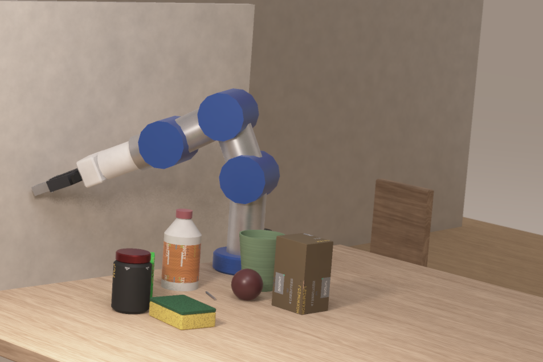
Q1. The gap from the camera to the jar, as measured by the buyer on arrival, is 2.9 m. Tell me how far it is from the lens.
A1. 2.9 m.

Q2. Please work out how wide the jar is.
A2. 0.06 m.

